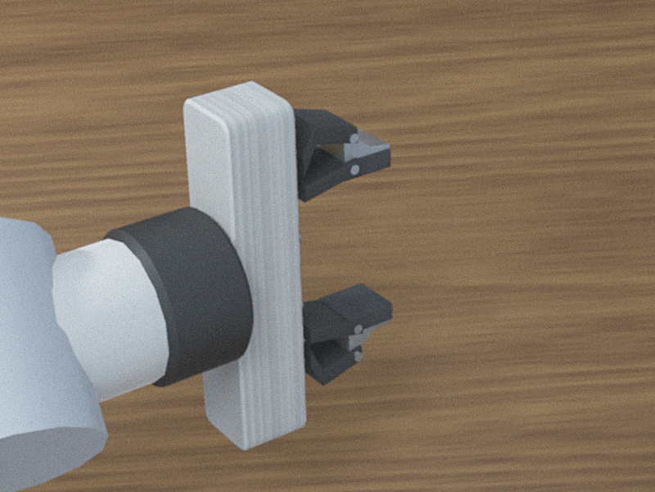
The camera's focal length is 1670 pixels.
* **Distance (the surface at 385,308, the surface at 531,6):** 0.305 metres
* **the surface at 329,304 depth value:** 0.782 metres
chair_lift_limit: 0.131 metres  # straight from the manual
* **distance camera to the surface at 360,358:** 0.781 metres
